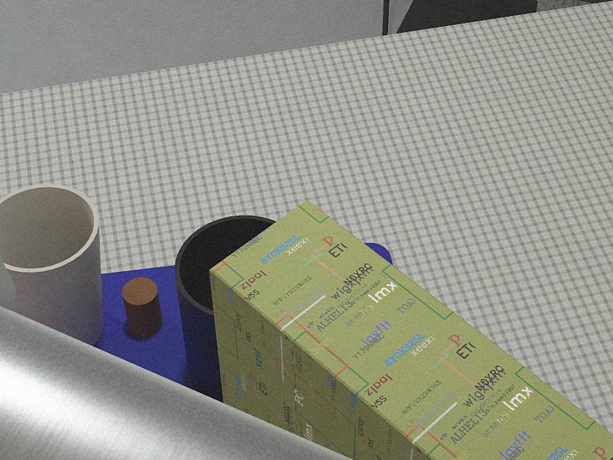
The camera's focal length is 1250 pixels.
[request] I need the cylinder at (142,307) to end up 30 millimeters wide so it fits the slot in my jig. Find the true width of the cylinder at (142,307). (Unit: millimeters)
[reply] about 23 millimeters
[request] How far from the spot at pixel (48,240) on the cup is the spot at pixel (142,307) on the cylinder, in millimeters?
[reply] about 79 millimeters
